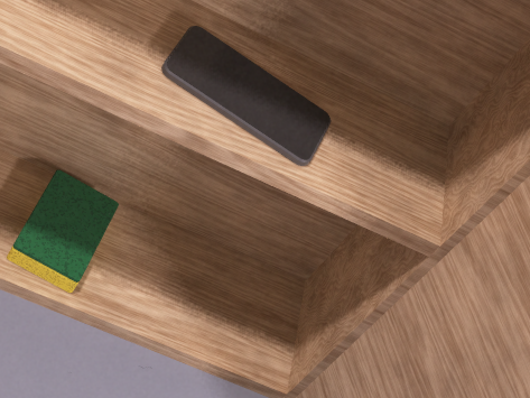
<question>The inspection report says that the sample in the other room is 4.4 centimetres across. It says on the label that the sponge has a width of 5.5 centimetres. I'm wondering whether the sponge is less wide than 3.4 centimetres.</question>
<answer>nope</answer>
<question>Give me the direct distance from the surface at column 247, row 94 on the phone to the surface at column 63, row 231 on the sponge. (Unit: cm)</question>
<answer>21.8</answer>
